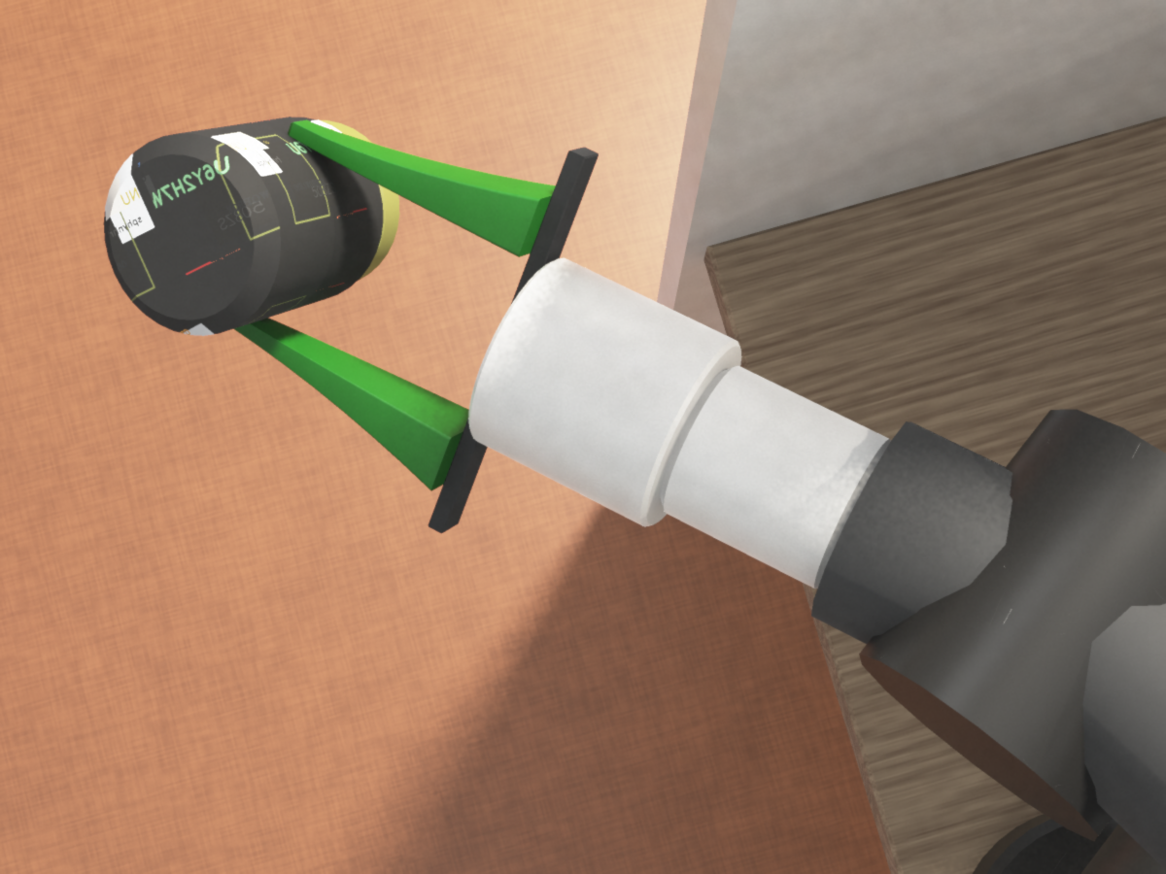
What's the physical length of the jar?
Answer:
Roughly 90 millimeters
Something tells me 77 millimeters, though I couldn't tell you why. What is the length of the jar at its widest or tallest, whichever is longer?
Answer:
Roughly 90 millimeters
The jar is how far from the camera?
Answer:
Roughly 654 millimeters
